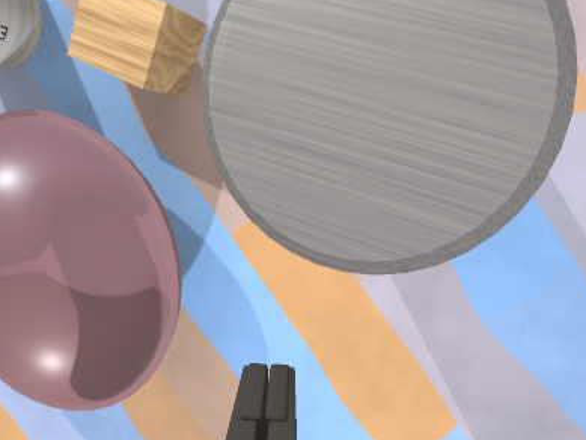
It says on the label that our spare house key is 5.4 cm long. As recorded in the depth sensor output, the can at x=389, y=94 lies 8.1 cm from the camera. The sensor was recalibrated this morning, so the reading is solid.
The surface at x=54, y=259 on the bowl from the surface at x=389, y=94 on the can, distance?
I get 23.7 cm.
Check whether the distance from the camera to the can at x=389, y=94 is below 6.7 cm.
no
